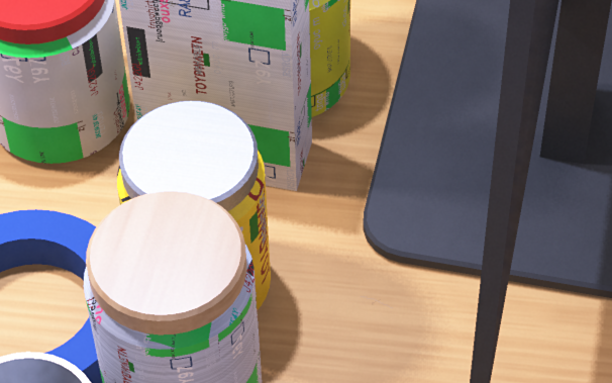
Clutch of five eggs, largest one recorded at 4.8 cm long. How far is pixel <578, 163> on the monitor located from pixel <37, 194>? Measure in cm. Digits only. 30.7
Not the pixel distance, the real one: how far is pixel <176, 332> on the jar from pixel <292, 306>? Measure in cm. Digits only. 17.5
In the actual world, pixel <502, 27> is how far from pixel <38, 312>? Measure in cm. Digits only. 32.8
